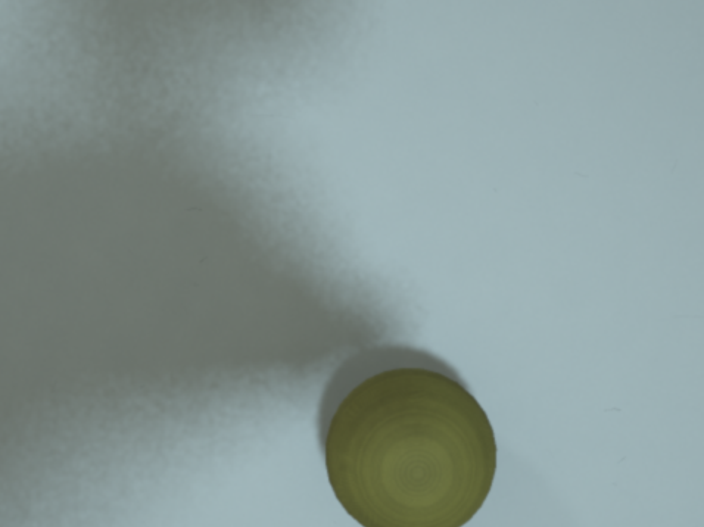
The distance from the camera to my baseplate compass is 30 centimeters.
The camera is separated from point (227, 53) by 34 centimeters.
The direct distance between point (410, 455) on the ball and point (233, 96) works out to 17 centimeters.
